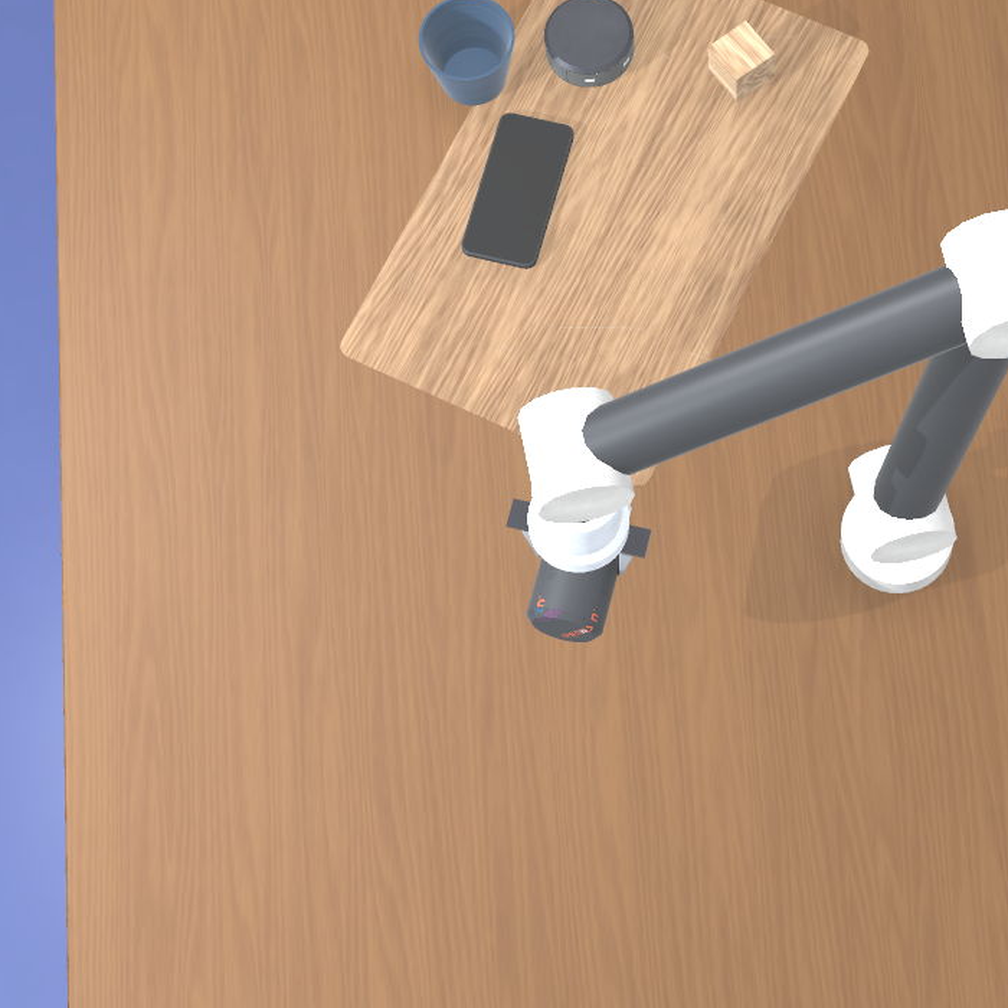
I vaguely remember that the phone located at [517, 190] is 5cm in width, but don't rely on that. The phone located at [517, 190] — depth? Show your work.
True span ~ 7.1 cm
Edge pixels: (481, 179), (553, 201)
Apparent span = sqrt((553 - 481)**2 + (201 - 179)**2) = 75 px
Focal length ~ 2840 px
Distance = focal length * true span / apparent span = 2840 * 7.1 / 75 = 268.9 cm
